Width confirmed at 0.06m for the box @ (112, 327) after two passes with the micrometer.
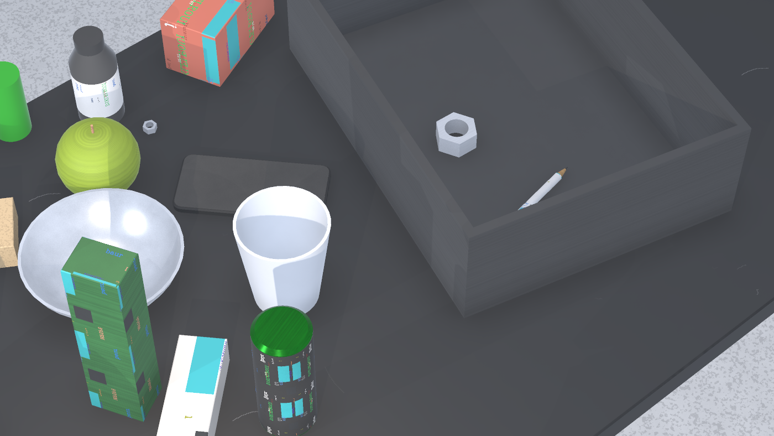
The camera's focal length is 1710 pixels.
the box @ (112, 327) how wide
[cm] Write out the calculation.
Physical size ≈ 6.0 cm (your figure)
Answer: 6.0 cm
